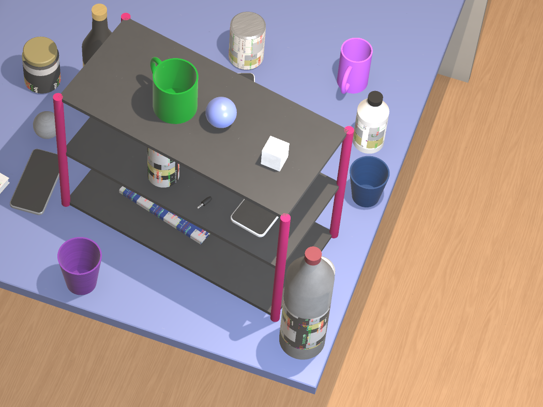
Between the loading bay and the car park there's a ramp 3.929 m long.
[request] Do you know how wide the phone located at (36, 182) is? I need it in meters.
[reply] 0.07 m
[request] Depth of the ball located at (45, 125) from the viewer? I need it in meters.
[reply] 3.74 m
